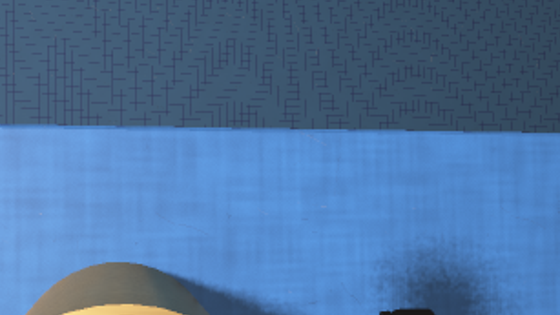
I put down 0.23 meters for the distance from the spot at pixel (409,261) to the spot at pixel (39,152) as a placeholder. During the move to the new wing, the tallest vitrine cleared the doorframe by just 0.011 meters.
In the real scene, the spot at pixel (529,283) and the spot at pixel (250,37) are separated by 0.857 meters, point to point.
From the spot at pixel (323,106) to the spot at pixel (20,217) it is 0.927 meters.
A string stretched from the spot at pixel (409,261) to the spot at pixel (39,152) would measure 0.19 meters.
